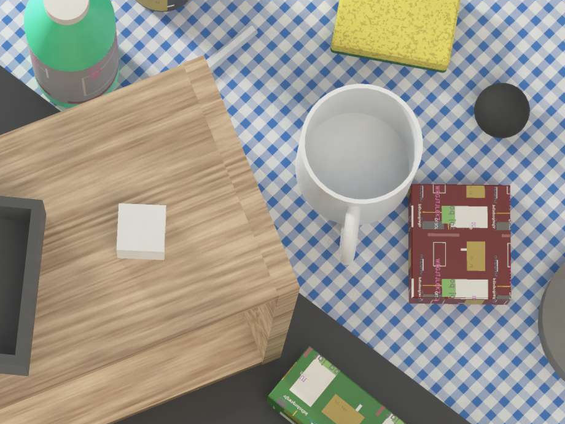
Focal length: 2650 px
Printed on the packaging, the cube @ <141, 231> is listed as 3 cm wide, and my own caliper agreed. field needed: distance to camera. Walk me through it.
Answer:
True size = 3.0 cm (from the question)
Opposite edges: (117, 230), (164, 232)
Apparent size = √((164 − 117)² + (232 − 230)²) = 47 px
Distance = focal length × true size / apparent size = 2650 × 3.0 / 47 = 169.1 cm
